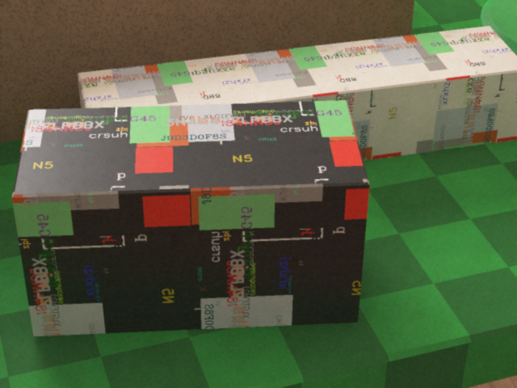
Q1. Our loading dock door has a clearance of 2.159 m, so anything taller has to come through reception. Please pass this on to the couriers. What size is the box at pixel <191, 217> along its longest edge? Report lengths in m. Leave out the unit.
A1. 0.126

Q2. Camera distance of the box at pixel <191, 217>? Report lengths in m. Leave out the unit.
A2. 0.389

